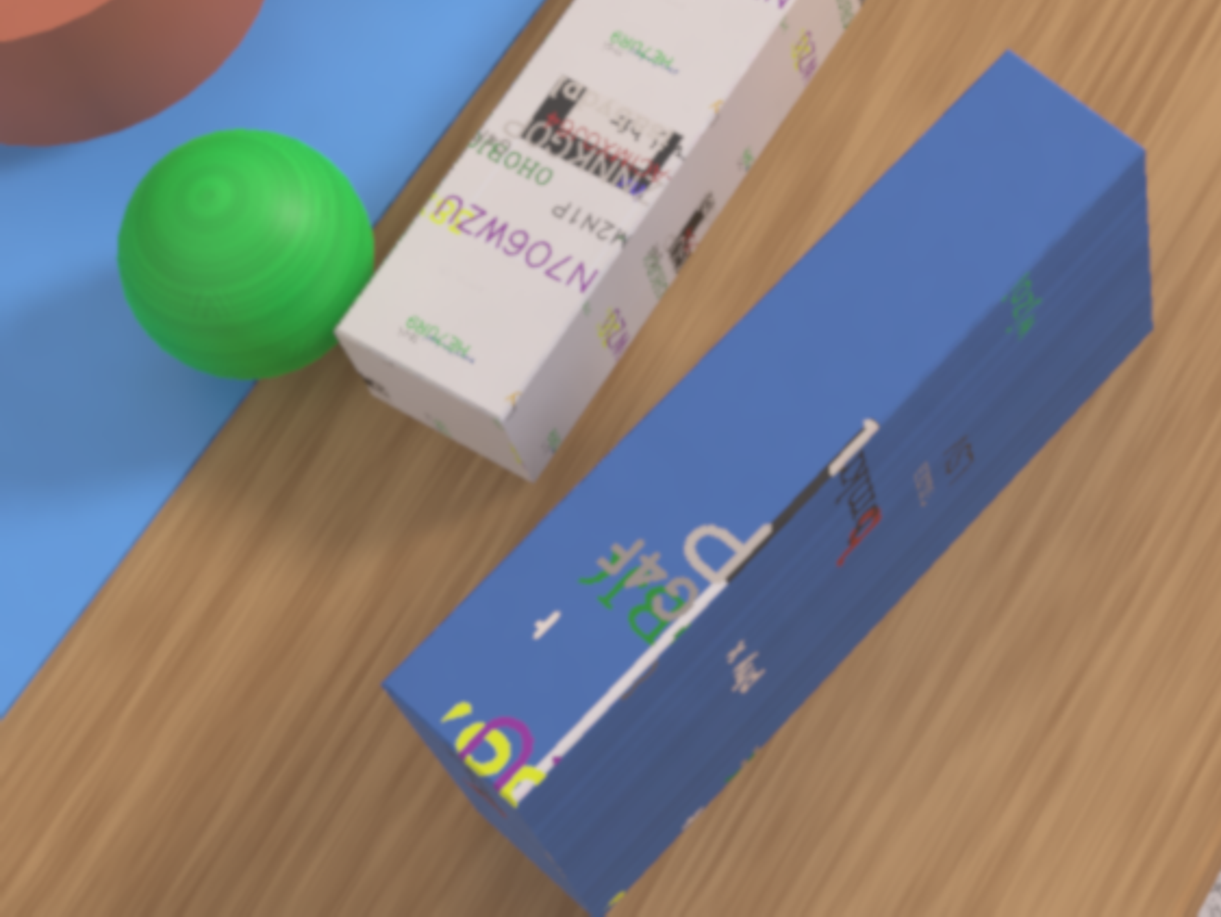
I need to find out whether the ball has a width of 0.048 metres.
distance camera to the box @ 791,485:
0.592 metres.
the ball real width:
0.053 metres.
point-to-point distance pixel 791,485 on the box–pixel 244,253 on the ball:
0.148 metres.
